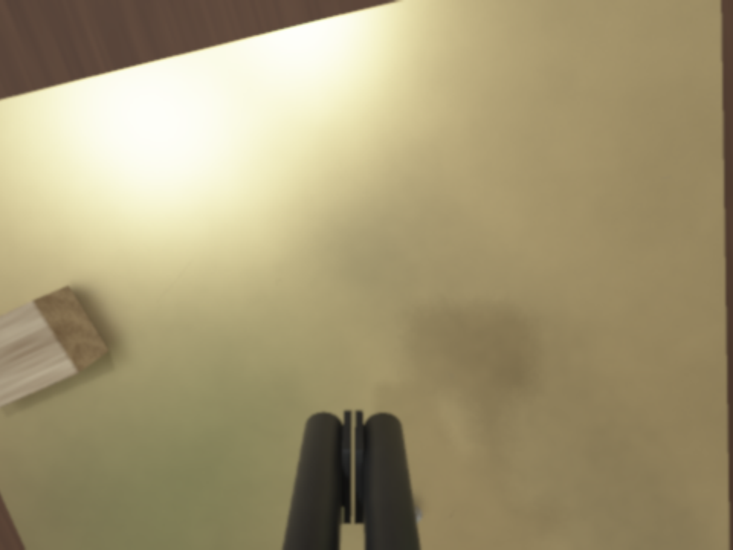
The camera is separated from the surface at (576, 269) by 225mm.
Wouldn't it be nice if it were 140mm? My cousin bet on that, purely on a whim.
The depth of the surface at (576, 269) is 225mm.
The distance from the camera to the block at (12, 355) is 210mm.
